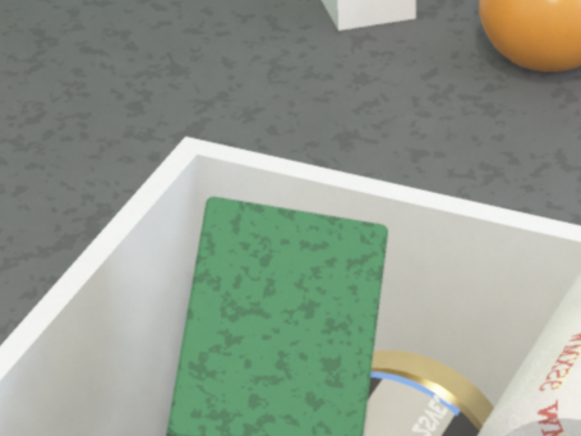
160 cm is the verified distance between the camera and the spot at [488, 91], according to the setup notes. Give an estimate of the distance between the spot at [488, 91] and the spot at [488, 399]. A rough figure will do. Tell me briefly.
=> It comes to 35 cm.
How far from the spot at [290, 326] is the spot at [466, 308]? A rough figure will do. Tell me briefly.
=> Straight line: 14 cm.
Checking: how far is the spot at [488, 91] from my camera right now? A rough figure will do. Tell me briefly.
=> That's 160 cm.
